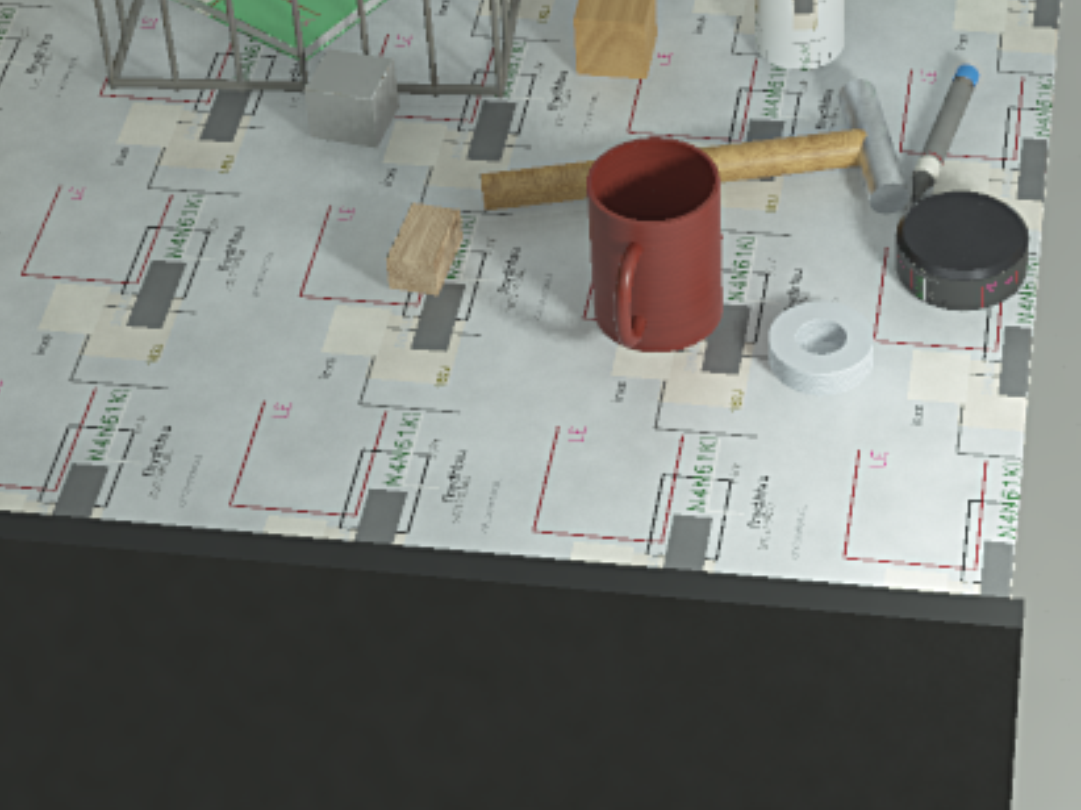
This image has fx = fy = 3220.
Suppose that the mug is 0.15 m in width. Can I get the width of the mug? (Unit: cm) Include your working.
Physical span ≈ 15.0 cm (given)
There's nothing to calculate: the width is 15.0 cm.
